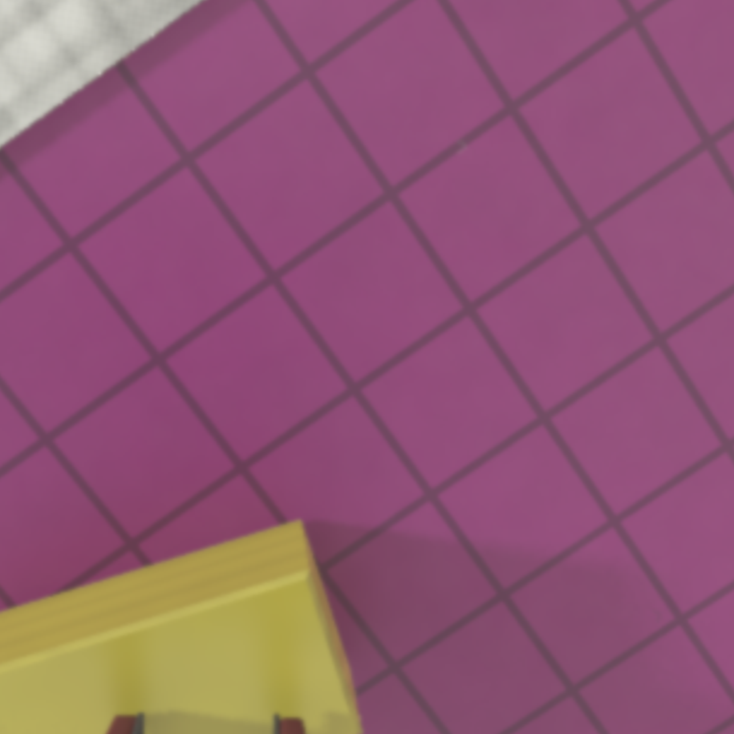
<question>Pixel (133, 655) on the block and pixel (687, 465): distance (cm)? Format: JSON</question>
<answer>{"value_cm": 7.5}</answer>
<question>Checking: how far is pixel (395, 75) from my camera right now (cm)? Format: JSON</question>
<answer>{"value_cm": 13.6}</answer>
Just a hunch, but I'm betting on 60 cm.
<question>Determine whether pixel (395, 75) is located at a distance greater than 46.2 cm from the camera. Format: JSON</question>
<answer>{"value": false}</answer>
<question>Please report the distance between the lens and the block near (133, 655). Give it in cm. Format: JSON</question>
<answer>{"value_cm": 13.1}</answer>
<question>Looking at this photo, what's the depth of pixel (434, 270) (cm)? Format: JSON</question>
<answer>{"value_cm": 14.2}</answer>
